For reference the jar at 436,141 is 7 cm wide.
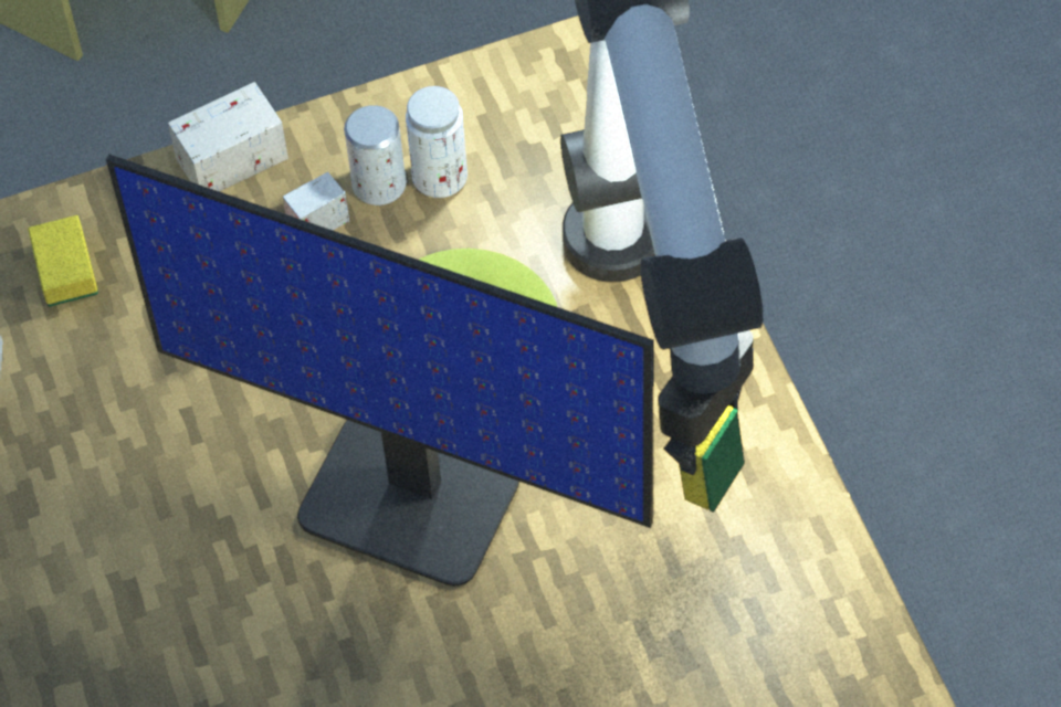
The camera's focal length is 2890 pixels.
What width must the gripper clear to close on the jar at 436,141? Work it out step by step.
Real span = 7.0 cm, as given
So the width is 7.0 cm.
